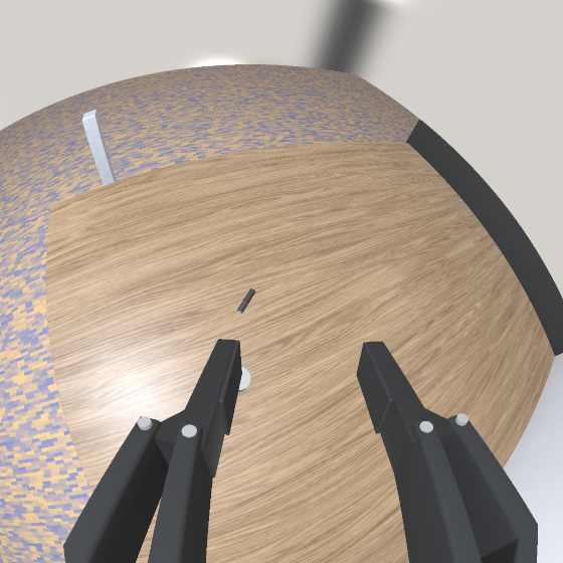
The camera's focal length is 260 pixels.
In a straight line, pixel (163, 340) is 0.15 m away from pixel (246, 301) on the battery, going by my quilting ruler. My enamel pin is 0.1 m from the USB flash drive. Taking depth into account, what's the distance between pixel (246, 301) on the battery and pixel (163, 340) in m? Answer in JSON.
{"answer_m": 0.15}
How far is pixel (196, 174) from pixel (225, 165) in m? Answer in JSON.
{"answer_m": 0.078}
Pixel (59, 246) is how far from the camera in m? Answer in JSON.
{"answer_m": 0.396}
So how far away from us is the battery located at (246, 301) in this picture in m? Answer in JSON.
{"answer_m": 0.418}
